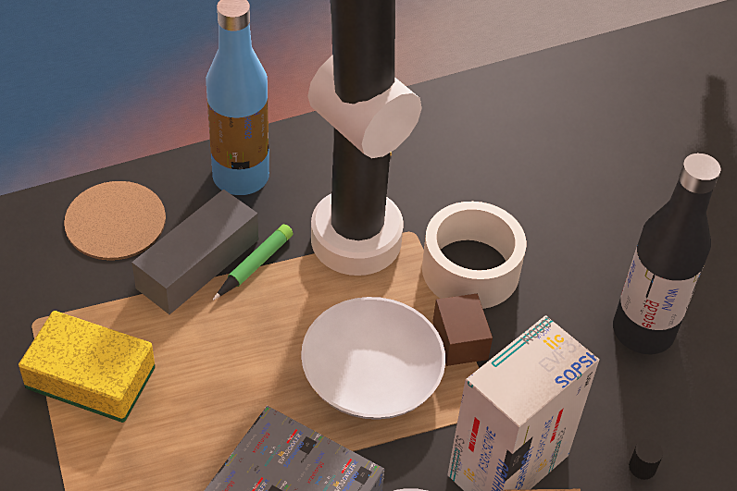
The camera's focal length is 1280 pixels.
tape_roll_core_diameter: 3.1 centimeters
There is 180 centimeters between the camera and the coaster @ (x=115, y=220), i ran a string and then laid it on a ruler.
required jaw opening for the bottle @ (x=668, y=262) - 8.1 centimeters
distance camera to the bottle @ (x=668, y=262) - 152.9 centimeters
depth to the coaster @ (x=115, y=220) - 180 centimeters
